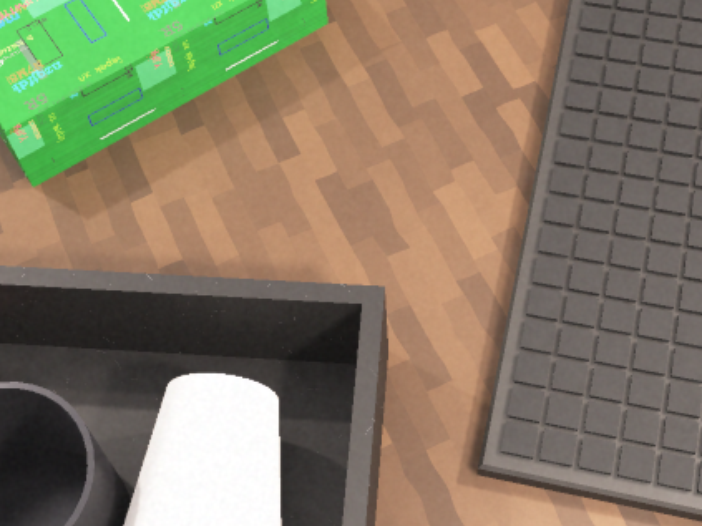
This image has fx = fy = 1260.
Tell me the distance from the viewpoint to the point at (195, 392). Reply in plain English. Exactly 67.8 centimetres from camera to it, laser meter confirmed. The depth at the point at (195, 392) is 67.8 centimetres.
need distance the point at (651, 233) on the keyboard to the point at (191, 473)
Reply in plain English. Measured in 3D, the distance from the point at (651, 233) on the keyboard to the point at (191, 473) is 32.6 centimetres.
